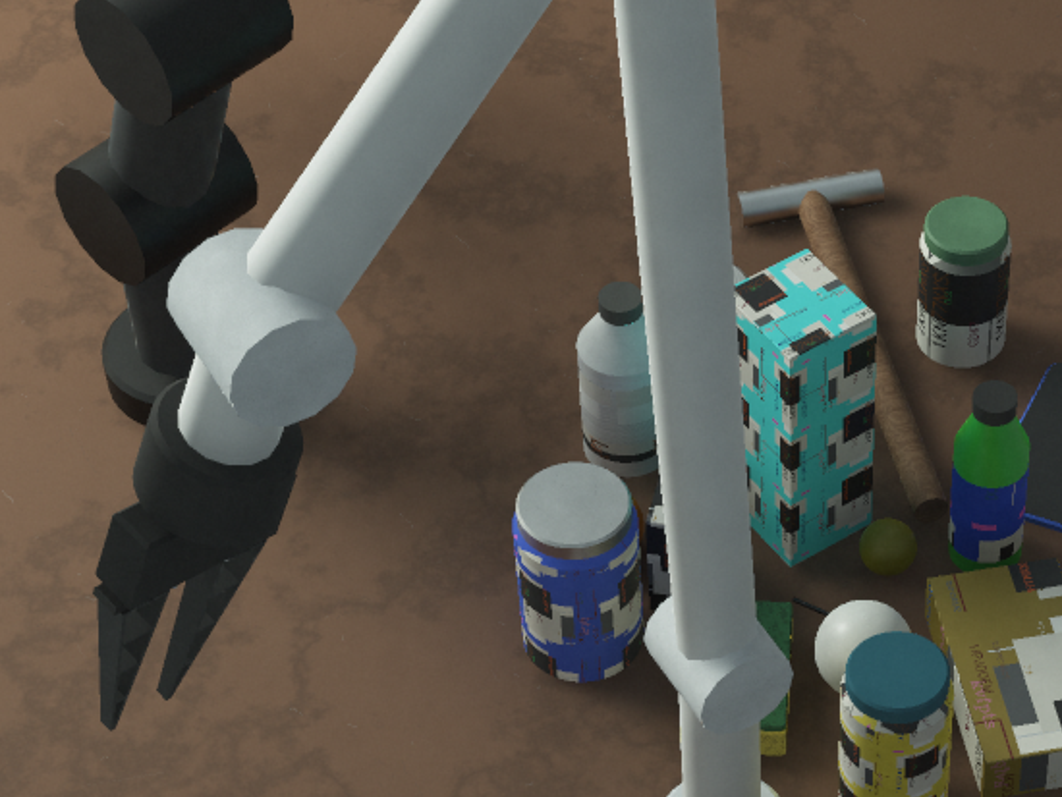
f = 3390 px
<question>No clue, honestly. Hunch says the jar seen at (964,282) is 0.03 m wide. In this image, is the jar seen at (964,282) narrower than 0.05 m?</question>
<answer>no</answer>
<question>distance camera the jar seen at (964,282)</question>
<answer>2.4 m</answer>
